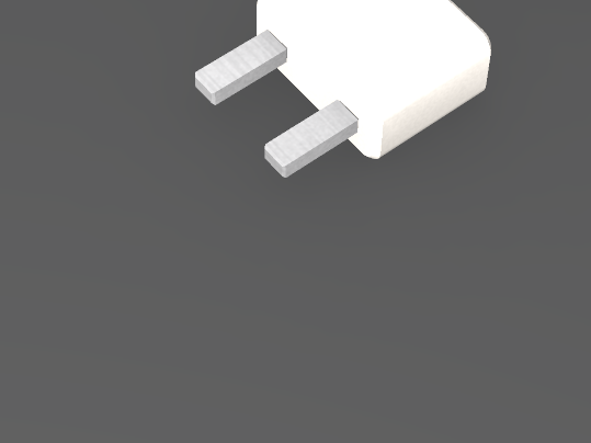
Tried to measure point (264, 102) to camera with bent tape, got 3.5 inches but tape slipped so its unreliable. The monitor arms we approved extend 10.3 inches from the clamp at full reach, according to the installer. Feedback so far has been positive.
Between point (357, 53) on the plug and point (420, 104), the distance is 0.6 inches.
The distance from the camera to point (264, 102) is 15.4 inches.
